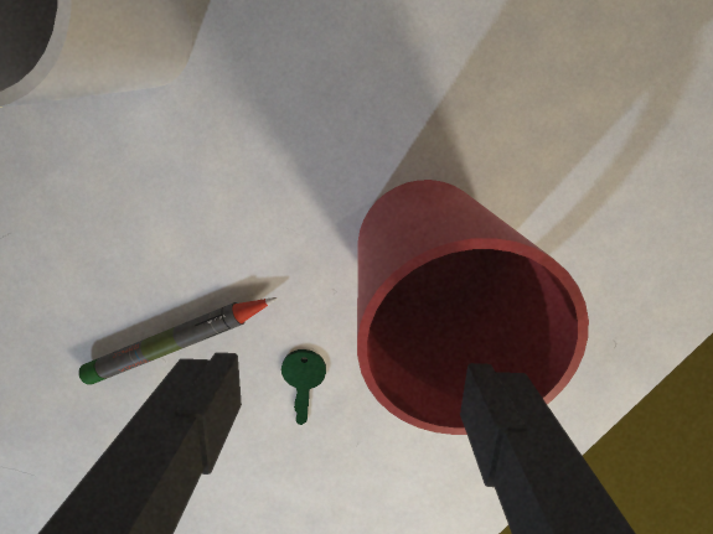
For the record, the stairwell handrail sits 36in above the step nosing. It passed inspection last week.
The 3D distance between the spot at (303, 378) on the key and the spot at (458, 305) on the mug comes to 4.1in.
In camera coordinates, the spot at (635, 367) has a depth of 9.3in.
